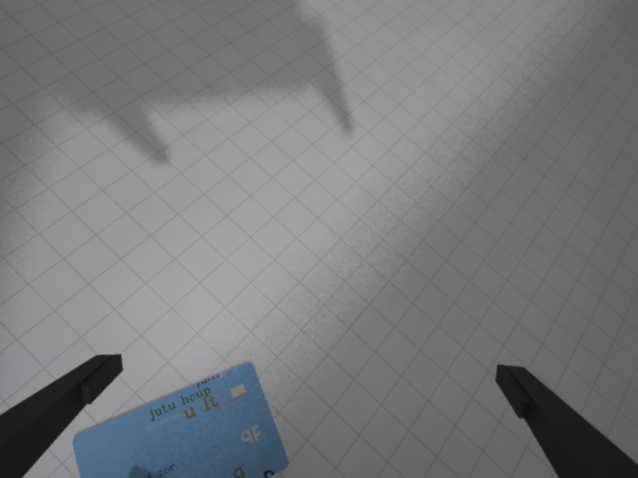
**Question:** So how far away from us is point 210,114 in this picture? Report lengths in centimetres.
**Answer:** approx. 27 centimeters

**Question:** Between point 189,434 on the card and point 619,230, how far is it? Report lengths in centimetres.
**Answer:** approx. 32.2 centimeters

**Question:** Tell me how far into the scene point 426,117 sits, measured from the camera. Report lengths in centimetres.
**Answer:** approx. 30.9 centimeters

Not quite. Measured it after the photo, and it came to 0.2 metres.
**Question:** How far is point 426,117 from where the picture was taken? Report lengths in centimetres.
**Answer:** 20 centimeters

